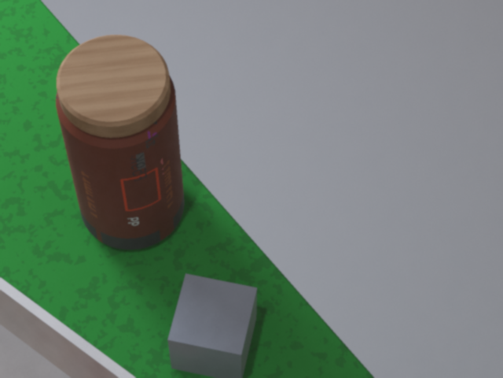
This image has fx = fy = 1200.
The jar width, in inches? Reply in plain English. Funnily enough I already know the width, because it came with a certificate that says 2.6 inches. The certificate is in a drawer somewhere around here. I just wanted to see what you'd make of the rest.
Edge to edge, the jar spans 2.6 inches.
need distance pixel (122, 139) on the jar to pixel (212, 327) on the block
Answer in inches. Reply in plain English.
The vector from pixel (122, 139) on the jar to pixel (212, 327) on the block has a length of 4.9 inches.
